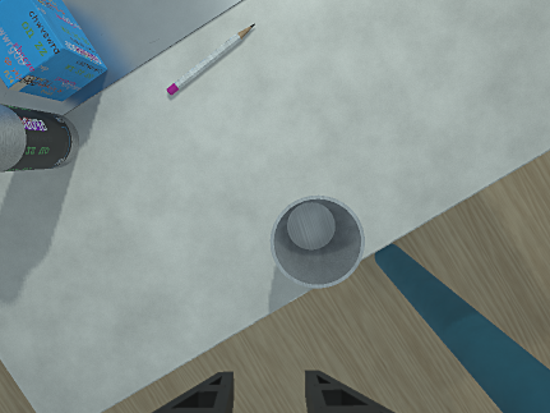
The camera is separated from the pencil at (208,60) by 38.8 cm.
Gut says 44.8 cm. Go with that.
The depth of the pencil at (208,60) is 38.8 cm.
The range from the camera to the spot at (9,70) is 31.7 cm.
